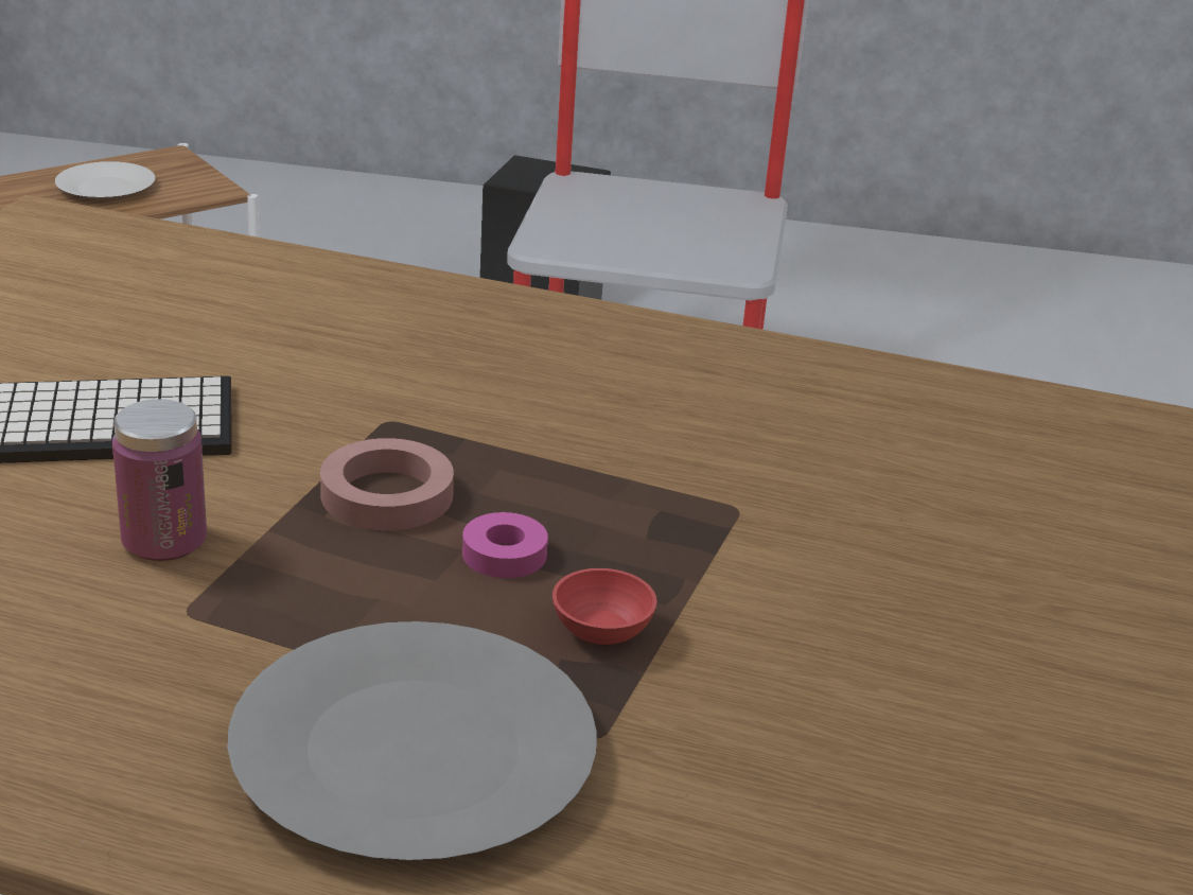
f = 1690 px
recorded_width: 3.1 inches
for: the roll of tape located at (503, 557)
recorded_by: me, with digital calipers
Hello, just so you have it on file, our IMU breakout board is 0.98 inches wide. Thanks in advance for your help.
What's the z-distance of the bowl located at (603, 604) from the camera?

60.5 inches

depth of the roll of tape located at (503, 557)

61.9 inches

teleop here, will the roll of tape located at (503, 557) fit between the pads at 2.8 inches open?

nope

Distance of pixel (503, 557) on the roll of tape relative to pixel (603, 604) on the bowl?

4.2 inches

